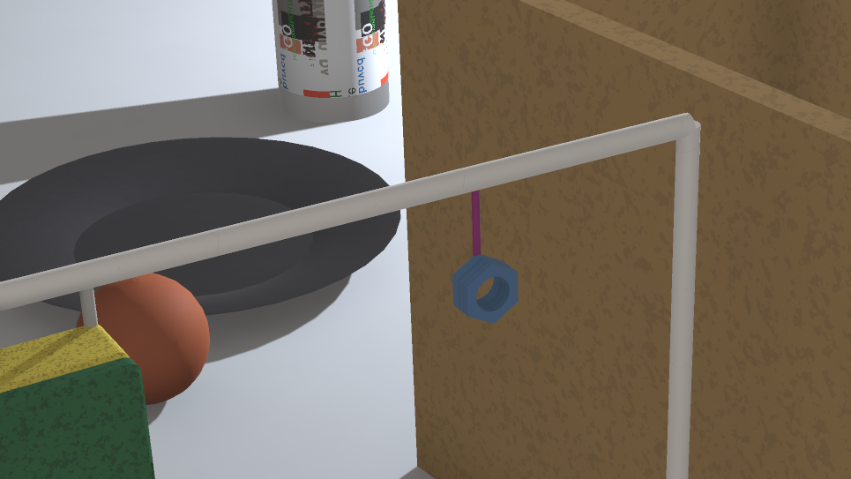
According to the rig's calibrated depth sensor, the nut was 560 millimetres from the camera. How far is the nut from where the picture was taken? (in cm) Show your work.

Distance from the camera ≈ 56.0 cm (your figure)
There's nothing to calculate: the depth is 56.0 cm.
